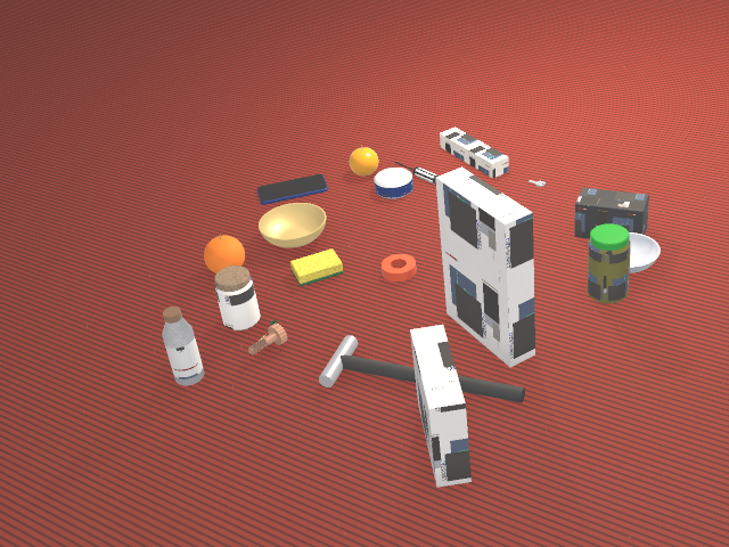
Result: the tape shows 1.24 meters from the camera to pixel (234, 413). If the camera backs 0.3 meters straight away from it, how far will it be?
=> 1.54 meters.
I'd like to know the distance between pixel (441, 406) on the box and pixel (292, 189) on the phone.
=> 0.72 meters.
